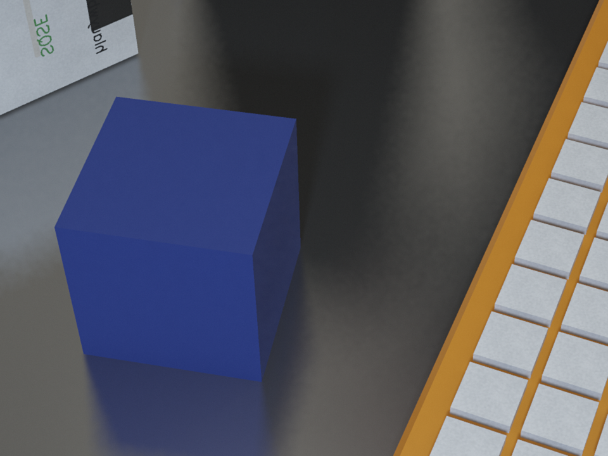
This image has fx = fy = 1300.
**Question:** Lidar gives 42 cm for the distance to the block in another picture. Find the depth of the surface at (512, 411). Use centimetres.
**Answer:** 34

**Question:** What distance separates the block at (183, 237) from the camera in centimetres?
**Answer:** 33

